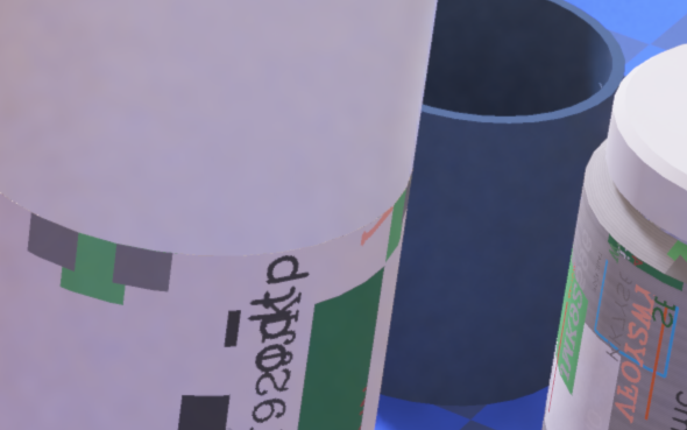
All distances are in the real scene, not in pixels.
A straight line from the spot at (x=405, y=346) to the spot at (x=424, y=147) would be 0.053 m long.
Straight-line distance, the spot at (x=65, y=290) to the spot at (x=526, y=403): 0.272 m.
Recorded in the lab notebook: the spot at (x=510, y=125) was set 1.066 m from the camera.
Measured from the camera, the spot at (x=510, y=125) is 1.066 m away.
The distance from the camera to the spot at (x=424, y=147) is 1.069 m.
